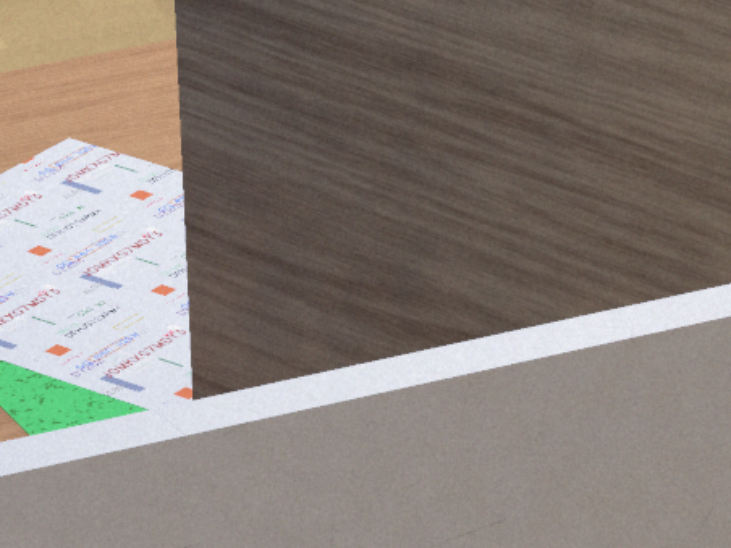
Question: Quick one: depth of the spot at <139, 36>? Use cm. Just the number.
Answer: 464

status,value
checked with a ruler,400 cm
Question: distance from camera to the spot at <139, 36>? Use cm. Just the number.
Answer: 400

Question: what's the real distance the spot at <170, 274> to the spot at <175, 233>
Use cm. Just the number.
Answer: 4

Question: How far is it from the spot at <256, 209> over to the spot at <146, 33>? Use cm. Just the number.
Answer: 217

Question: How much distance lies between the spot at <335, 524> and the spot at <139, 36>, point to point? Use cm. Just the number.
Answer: 267

